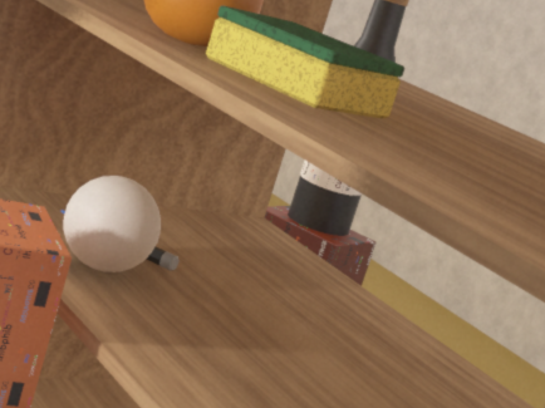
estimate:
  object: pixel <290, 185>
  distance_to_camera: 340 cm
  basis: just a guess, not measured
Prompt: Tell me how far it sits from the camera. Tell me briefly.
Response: 481.8 cm from the camera.

